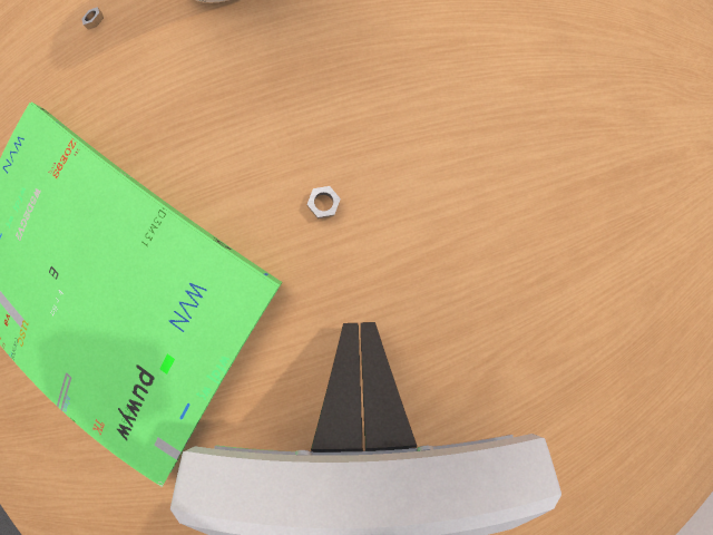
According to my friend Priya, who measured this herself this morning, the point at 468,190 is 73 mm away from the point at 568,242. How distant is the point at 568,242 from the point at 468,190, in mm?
73 mm
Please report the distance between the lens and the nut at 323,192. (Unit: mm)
146 mm
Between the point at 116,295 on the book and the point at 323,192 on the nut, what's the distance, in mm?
107 mm
